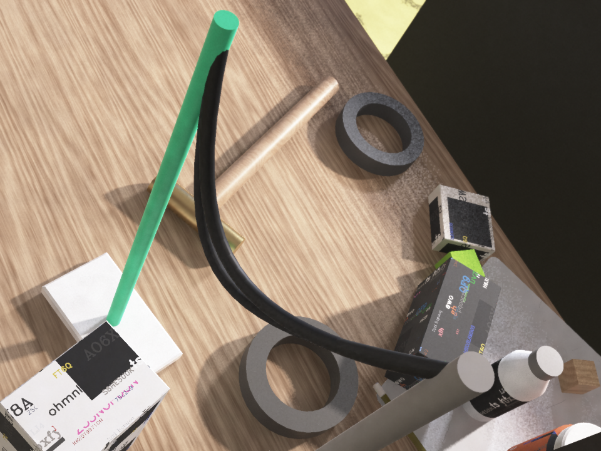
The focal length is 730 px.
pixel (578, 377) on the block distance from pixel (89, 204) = 55.8 cm
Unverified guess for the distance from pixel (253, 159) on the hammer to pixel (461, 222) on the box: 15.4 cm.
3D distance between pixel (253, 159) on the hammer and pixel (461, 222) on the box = 25.8 cm
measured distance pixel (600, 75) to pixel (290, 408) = 78.6 cm
